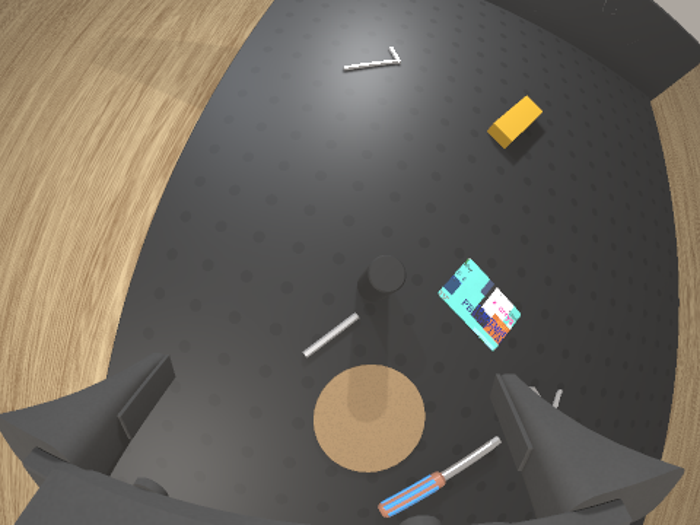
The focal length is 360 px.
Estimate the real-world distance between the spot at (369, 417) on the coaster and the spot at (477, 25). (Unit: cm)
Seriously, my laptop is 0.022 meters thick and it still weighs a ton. Looks like 57.2 cm.
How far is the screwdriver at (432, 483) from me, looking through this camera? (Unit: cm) 28.1 cm, roughly.
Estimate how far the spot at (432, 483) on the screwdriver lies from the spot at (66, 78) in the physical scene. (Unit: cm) About 200.7 cm apart.
